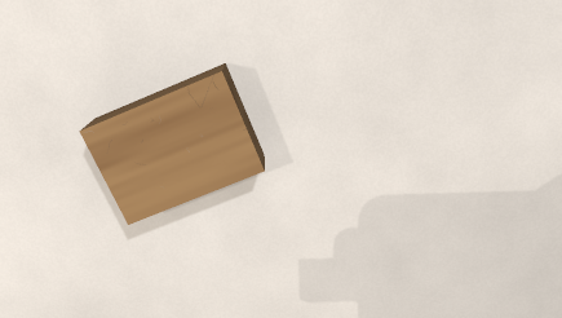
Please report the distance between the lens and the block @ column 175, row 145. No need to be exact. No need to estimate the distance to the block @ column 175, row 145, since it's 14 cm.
14 cm
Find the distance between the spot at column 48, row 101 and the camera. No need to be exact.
approximately 15 cm
